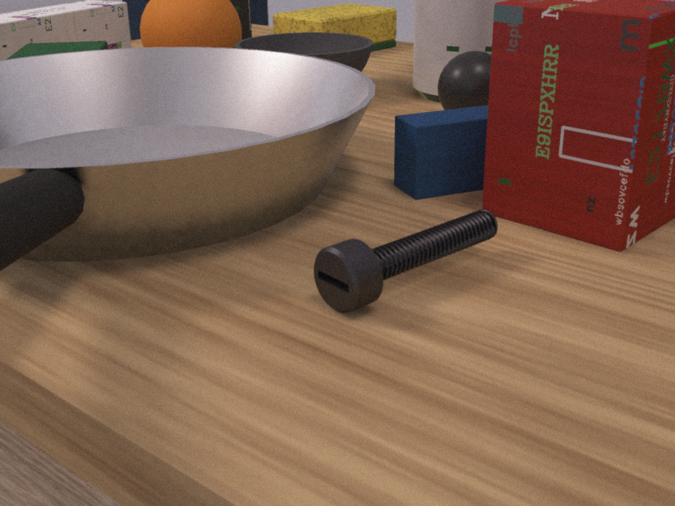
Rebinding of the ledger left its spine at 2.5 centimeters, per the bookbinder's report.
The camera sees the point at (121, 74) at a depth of 49 centimeters.
